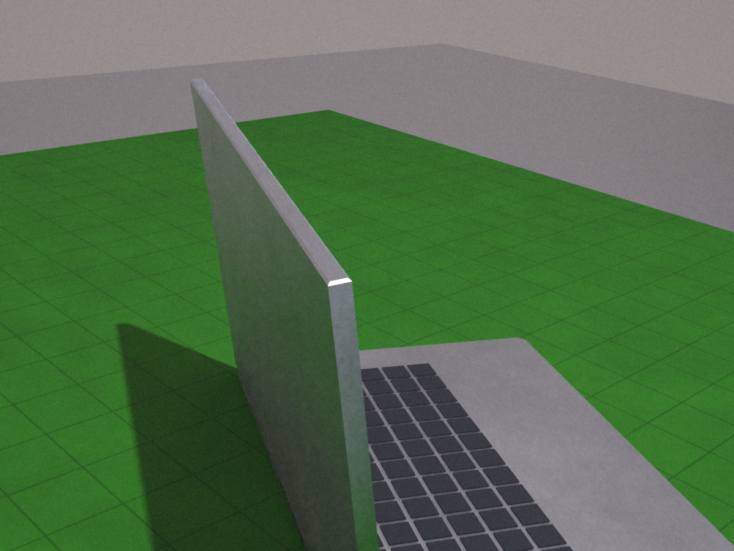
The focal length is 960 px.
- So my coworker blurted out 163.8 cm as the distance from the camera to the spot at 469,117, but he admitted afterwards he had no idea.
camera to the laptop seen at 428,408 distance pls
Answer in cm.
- Roughly 62.8 cm from the viewpoint.
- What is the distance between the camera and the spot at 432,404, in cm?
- Close to 63.4 cm.
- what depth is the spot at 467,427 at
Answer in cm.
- Roughly 60.8 cm from the viewpoint.
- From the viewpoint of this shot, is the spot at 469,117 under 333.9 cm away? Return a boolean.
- false
